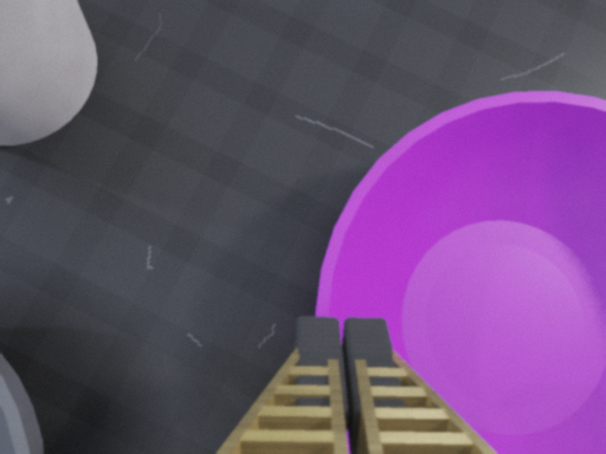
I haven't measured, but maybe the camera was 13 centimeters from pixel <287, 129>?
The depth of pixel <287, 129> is 17 centimeters.
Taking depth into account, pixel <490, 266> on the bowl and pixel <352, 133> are 6 centimeters apart.
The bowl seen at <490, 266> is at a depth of 16 centimeters.
